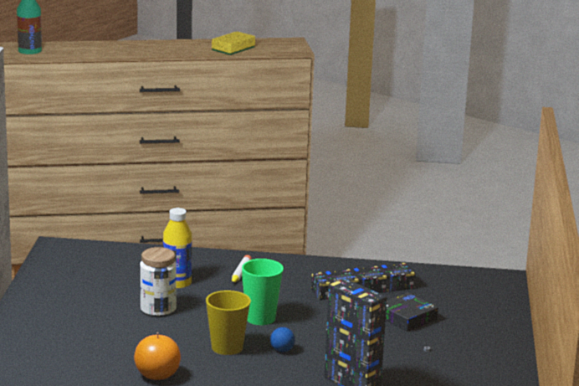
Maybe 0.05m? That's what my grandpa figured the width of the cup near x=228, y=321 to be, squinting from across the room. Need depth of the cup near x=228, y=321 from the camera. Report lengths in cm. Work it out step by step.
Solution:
Real size ≈ 6.5 cm
Edges: (208, 322), (246, 322)
Size in pixels = 246 - 208 = 38 px
Focal length ≈ 1560 px
Depth = focal length × real size / size in pixels = 1560 × 6.5 / 38 = 266.8 cm
